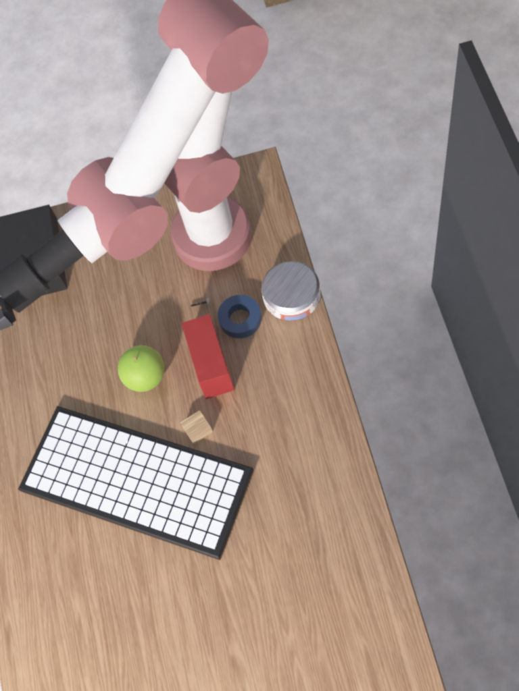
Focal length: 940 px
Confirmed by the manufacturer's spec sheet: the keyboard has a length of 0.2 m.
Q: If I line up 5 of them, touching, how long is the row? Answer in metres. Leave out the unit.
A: 1
